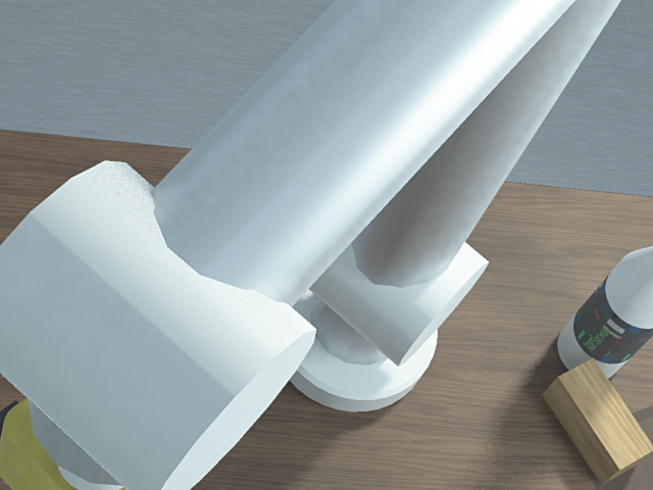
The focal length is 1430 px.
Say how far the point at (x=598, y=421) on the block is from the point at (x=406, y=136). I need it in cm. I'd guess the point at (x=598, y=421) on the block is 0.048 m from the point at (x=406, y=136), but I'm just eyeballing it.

63

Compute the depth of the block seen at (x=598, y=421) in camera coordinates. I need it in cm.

119.3

